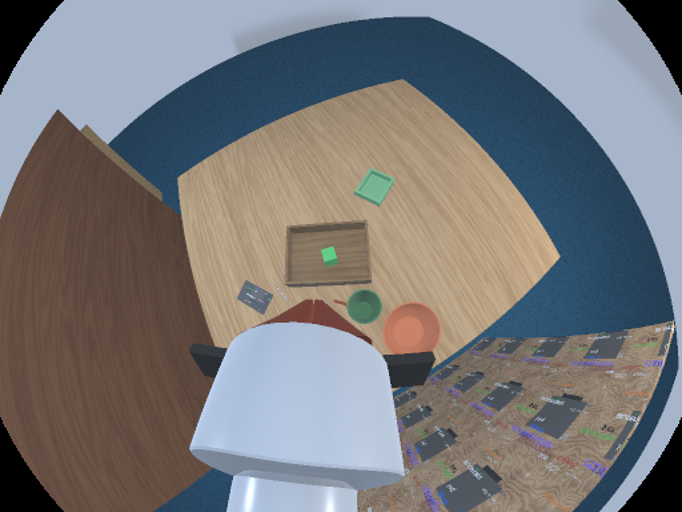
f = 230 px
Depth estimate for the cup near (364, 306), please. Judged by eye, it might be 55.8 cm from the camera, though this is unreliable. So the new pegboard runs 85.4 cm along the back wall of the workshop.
51.3 cm
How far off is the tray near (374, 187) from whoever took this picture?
60.5 cm
